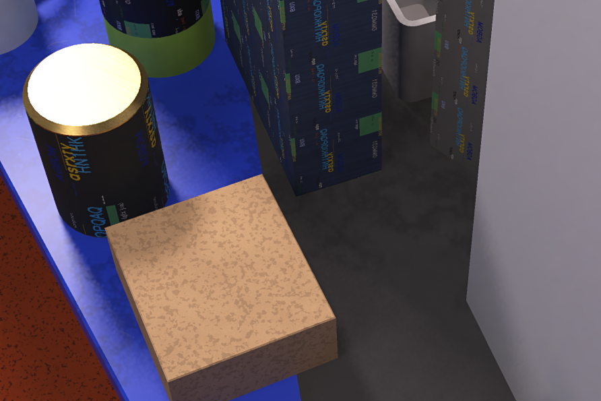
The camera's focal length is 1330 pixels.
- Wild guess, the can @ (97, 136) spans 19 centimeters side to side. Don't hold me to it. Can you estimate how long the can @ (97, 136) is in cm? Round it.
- 11 centimeters
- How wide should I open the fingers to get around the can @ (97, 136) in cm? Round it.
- 7 centimeters
